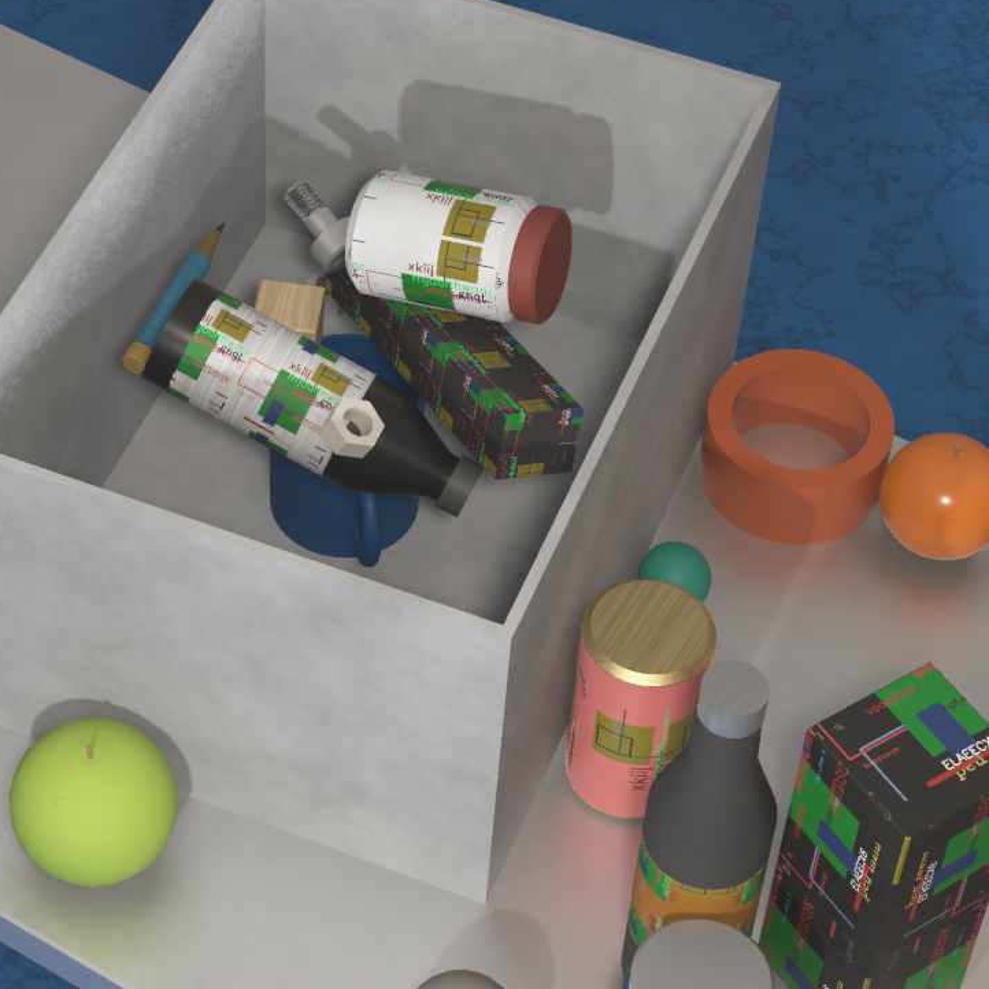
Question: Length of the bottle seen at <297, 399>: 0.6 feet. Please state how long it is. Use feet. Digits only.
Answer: 0.6

